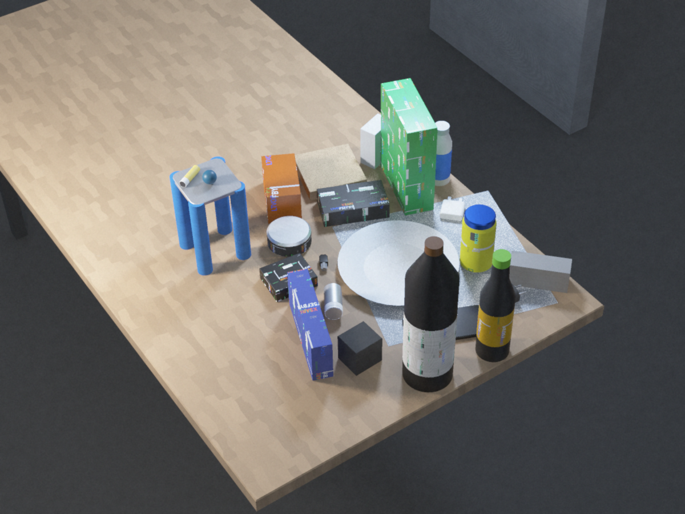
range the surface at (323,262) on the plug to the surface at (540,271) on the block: 0.4 m
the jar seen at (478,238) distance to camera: 2.3 m
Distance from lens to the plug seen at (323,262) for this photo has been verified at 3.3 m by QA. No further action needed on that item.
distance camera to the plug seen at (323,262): 3.3 m
